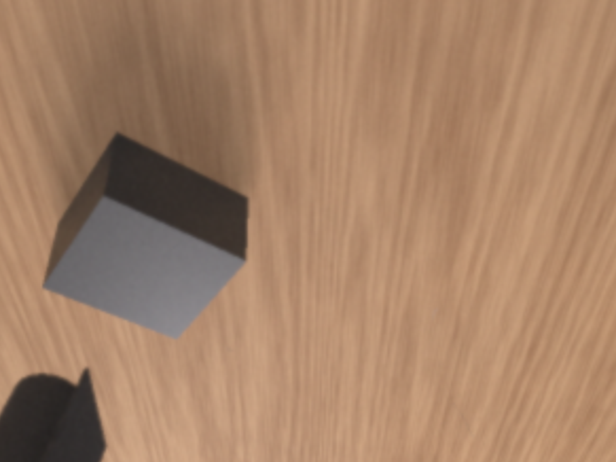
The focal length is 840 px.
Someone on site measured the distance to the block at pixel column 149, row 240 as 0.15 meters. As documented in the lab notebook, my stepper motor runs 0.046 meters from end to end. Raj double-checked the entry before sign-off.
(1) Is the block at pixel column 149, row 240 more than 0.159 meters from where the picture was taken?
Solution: No
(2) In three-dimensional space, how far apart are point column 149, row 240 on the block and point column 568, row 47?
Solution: Around 0.079 meters
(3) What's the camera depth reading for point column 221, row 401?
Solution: Around 0.213 meters
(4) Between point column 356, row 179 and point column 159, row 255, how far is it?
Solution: Around 0.04 meters
